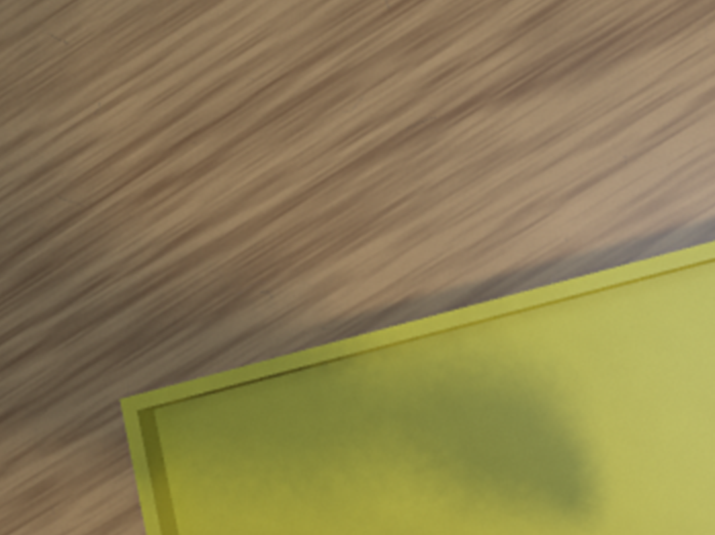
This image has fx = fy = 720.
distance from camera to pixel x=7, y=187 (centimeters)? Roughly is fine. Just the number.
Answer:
26
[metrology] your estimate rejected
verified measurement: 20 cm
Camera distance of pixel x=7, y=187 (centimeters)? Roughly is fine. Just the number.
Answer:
20
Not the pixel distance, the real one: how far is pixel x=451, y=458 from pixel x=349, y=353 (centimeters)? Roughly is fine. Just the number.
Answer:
3
